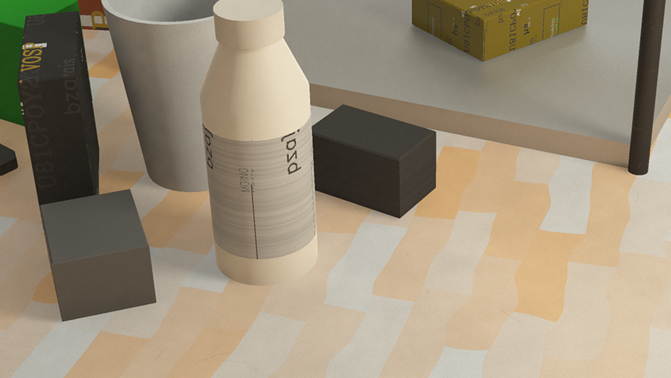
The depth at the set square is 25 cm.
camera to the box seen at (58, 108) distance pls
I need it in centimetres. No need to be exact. 62 cm
